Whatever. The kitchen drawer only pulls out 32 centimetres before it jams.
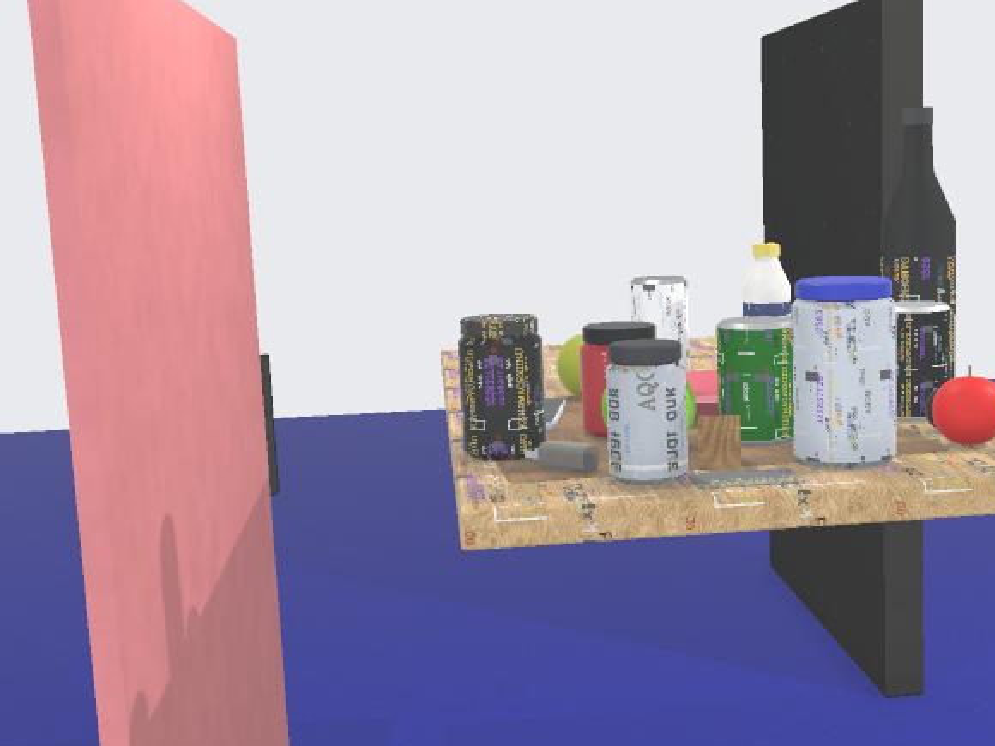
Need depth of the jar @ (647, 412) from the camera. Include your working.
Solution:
True size ~ 11.5 cm
Endpoints: (644, 340), (648, 484)
Apparent size = sqrt((648 - 644)**2 + (484 - 340)**2) = 144 px
Focal length ~ 1490 px
Depth = focal length * true size / apparent size = 1490 * 11.5 / 144 = 119.0 cm
